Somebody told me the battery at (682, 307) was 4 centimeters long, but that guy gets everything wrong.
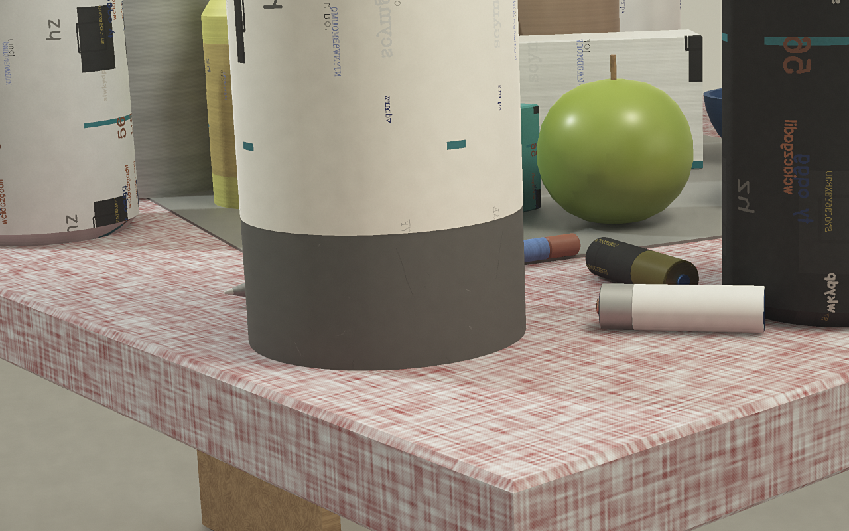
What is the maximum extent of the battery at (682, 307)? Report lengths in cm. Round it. 5 centimeters
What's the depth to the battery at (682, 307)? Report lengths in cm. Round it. 47 centimeters
